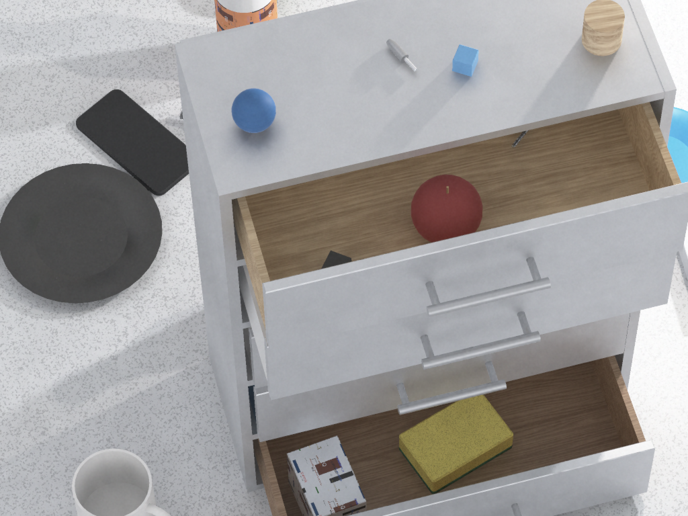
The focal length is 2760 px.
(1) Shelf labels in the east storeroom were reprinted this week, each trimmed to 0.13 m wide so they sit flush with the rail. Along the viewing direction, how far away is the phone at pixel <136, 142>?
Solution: 3.42 m
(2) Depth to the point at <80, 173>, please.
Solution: 3.39 m
